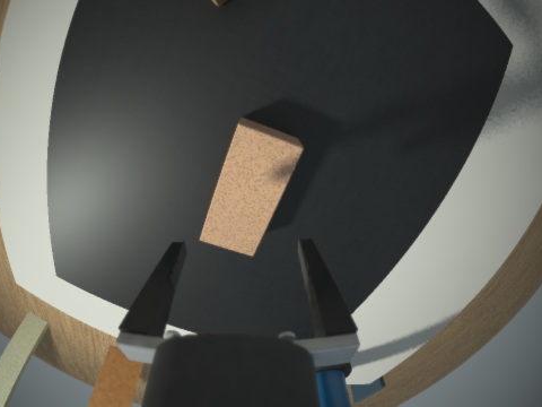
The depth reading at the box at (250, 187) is 16.4 cm.
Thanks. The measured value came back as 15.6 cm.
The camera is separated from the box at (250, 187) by 15.6 cm.
